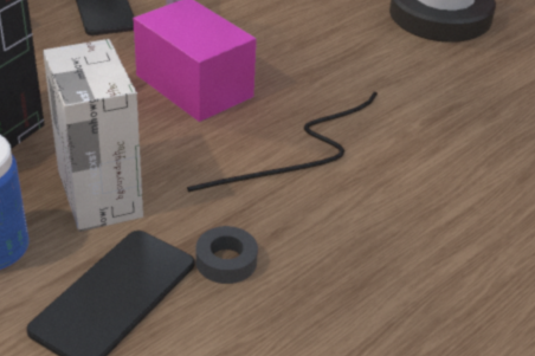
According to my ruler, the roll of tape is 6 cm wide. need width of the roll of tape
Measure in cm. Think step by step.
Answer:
Actual span = 6.0 cm (your figure)
No estimate is needed, so the answer is 6.0 cm.
